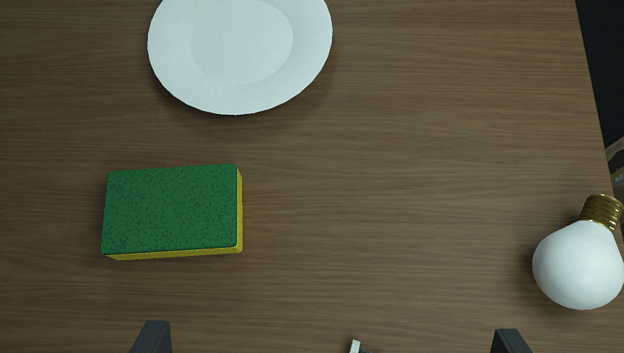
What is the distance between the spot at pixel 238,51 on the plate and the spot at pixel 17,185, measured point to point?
235 millimetres

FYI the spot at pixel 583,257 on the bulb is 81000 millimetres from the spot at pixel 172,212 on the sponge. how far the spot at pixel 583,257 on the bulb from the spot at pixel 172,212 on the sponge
81000 millimetres can't be right. It looks like about 302 millimetres.

